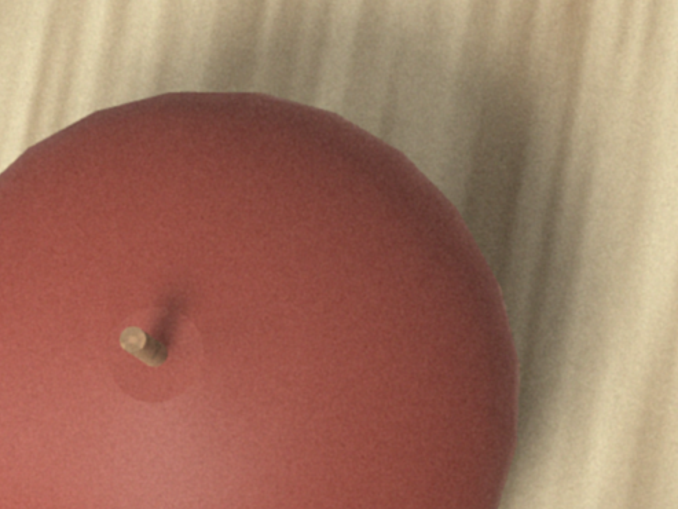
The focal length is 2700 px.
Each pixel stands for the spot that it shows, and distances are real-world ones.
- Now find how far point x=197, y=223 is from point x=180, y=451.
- They're about 2.3cm apart.
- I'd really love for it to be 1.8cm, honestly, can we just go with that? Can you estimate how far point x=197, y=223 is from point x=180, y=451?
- About 2.3cm apart.
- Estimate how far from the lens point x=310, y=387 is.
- Estimated at 27.1cm.
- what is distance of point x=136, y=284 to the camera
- About 27.3cm.
